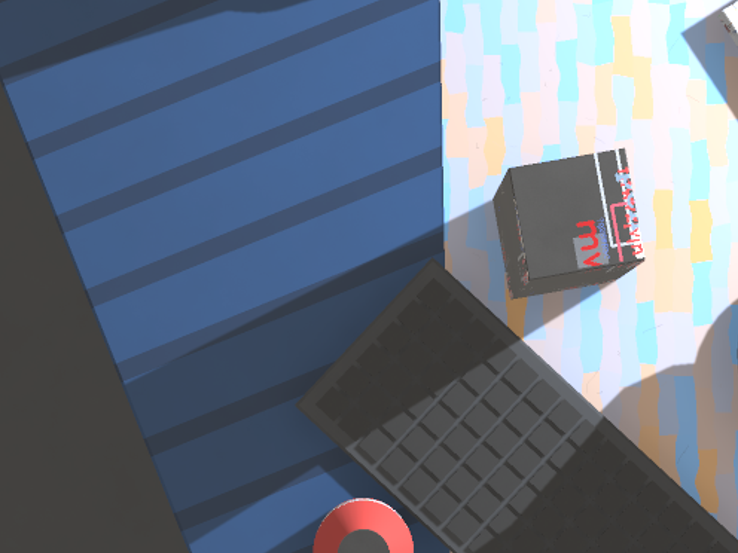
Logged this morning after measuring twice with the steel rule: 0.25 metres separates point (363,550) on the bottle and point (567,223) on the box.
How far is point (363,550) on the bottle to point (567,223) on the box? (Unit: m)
0.25
